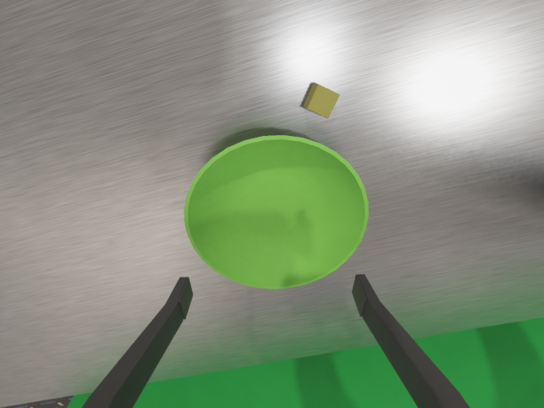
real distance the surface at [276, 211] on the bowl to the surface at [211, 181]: 7 centimetres
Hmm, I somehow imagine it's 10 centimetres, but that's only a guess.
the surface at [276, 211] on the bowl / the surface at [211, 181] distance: 7 centimetres
